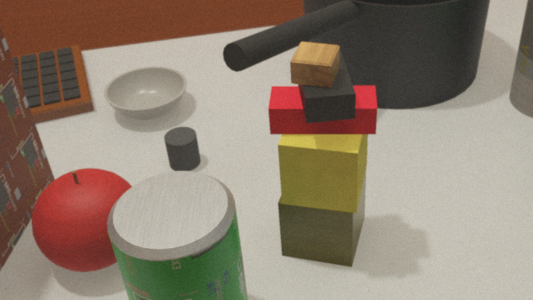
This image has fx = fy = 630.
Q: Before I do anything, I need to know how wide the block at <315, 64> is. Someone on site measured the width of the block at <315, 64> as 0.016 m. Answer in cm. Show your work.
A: Actual span = 1.6 cm (as stated)
No estimate is needed, so the answer is 1.6 cm.
